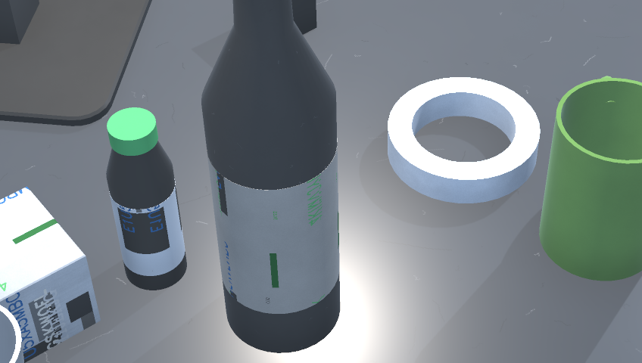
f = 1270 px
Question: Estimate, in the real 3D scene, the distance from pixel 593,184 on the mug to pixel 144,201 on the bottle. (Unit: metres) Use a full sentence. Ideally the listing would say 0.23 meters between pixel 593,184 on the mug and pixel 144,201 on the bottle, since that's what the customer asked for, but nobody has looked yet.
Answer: In the real scene, pixel 593,184 on the mug and pixel 144,201 on the bottle are separated by 0.282 m, point to point.

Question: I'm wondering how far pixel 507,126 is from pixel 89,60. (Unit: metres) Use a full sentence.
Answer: From pixel 89,60 to pixel 507,126 it is 0.336 m.

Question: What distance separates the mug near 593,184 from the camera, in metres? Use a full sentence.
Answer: The camera depth at the mug near 593,184 is 0.799 m.

